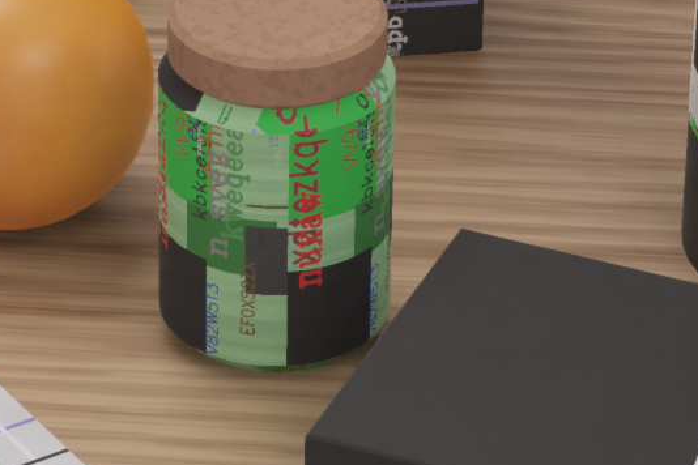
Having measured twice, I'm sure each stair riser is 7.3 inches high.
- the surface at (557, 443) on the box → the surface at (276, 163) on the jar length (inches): 4.6
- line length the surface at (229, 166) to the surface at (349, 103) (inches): 1.4
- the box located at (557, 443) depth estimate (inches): 46
